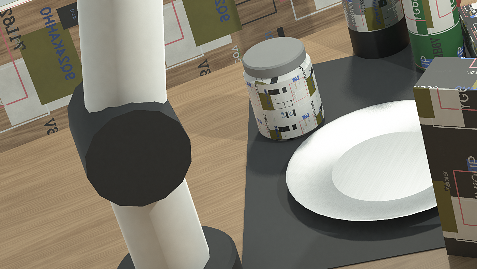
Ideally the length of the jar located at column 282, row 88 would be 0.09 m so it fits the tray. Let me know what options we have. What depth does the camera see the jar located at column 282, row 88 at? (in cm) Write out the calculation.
Physical size ≈ 12.3 cm
Opposite edges: (269, 39), (295, 138)
Apparent size = √((295 - 269)² + (138 - 39)²) = 102 px
Focal length ≈ 1170 px
Distance = focal length × physical size / apparent size = 1170 × 12.3 / 102 = 141.1 cm
